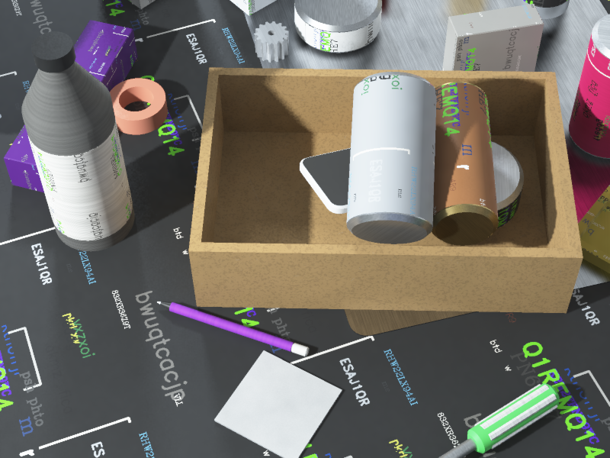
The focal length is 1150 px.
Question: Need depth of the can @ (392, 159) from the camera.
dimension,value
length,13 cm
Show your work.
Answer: Actual size ≈ 13.0 cm (given)
Edges: (389, 243), (394, 72)
Apparent size = √((394 − 389)² + (243 − 72)²) = 171 px
Distance = focal length × actual size ÷ apparent size = 1150 × 13.0 ÷ 171 = 87.4 cm
